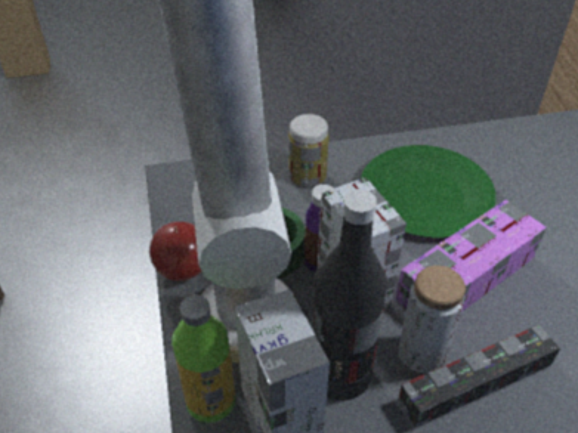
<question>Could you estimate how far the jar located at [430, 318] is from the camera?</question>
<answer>74.6 cm</answer>
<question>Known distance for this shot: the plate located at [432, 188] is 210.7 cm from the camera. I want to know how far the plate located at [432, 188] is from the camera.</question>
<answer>210.7 cm</answer>
